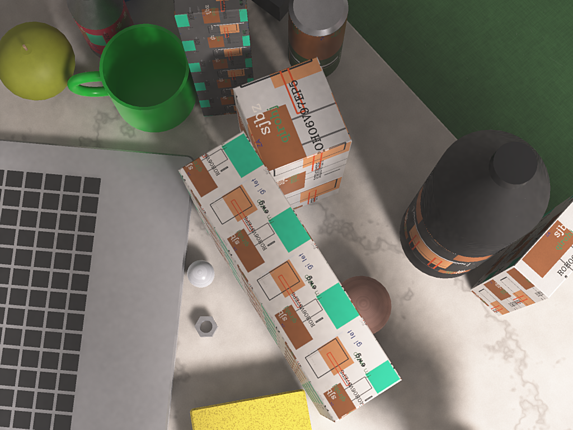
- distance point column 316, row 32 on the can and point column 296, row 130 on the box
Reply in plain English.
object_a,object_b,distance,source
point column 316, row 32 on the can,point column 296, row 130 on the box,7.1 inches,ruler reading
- 7.1 inches
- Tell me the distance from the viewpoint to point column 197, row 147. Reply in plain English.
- The camera is 53.1 inches from point column 197, row 147.
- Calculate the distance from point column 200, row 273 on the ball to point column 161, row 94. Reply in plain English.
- Straight line: 9.9 inches.
